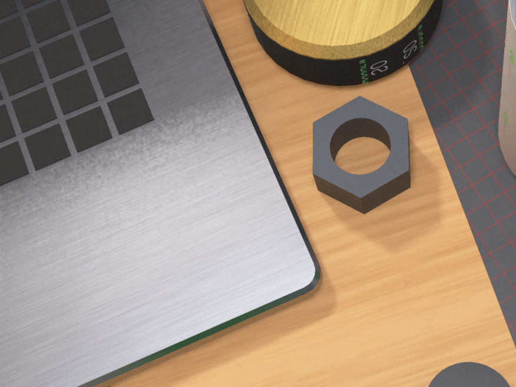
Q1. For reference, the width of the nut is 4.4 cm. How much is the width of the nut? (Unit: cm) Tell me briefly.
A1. 4.4 cm wide.

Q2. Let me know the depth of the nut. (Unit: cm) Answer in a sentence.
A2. The depth is 56.8 cm.

